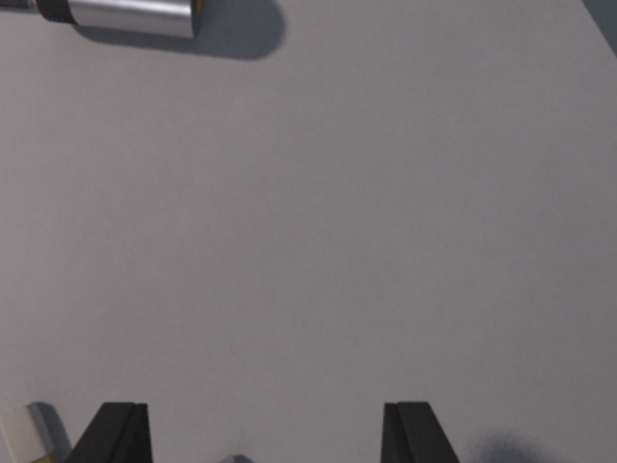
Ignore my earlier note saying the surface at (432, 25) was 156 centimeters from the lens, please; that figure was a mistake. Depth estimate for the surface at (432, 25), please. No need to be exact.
About 26 centimeters from the camera.
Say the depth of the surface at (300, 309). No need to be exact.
The surface at (300, 309) sits about 24 centimeters away.
